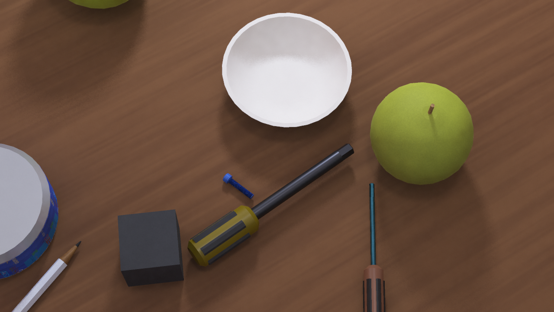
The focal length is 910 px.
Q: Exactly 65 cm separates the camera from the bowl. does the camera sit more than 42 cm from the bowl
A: yes
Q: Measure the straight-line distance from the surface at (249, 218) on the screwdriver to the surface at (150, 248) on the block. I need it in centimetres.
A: 7 cm
